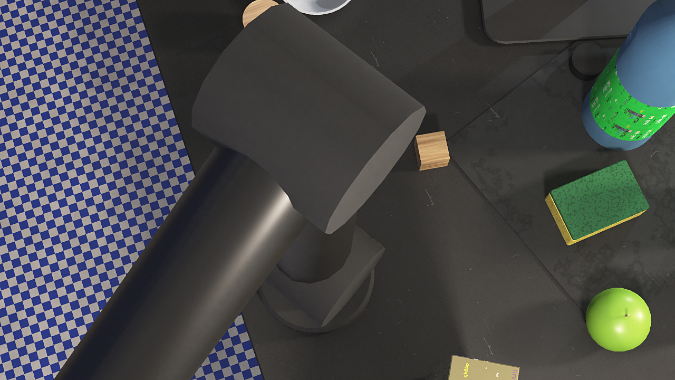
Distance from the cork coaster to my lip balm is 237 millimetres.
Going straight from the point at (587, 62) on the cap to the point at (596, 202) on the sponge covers 174 millimetres.
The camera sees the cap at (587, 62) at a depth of 1161 millimetres.
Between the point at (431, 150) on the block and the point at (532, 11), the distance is 220 millimetres.
